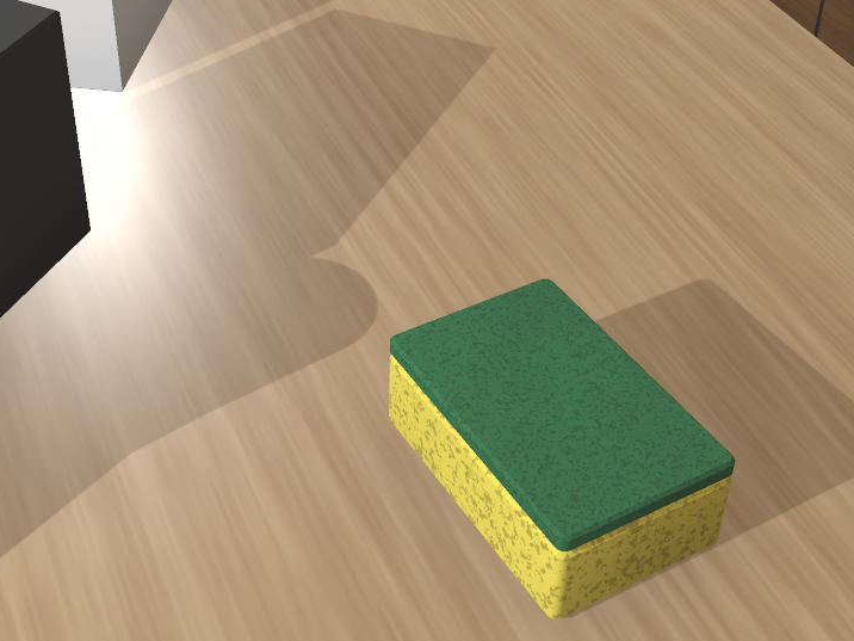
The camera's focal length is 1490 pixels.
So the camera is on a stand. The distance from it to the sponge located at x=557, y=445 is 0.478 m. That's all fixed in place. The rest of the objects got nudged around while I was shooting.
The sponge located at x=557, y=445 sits 0.478 m from the camera.
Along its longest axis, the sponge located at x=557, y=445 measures 0.112 m.
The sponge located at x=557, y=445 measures 0.077 m across.
